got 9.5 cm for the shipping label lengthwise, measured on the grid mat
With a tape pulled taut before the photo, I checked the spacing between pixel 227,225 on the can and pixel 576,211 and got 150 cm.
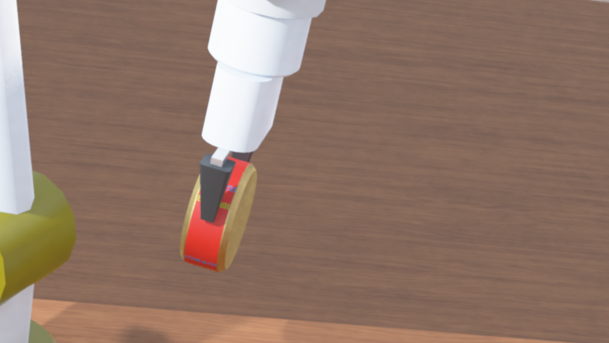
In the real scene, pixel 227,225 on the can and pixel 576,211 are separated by 150 cm, point to point.
